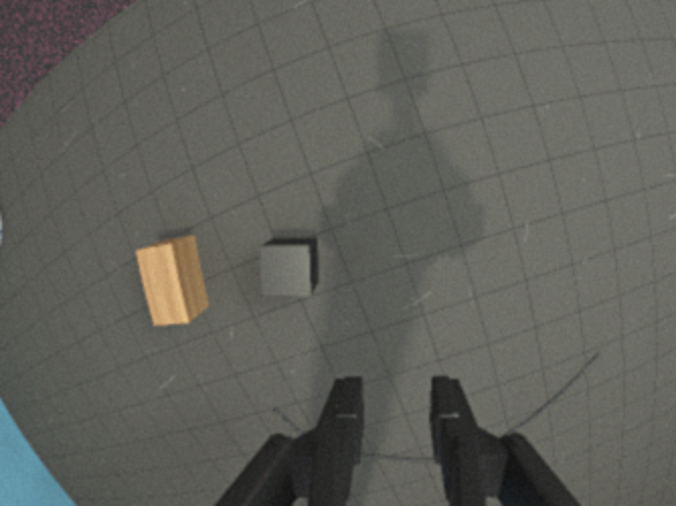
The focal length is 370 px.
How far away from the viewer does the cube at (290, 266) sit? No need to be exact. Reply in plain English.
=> The cube at (290, 266) has a depth from the camera of 26 centimeters.
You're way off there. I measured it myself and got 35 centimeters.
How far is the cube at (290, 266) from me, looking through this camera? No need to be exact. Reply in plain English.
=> Seen from the camera, the cube at (290, 266) lies at a depth of 35 centimeters.
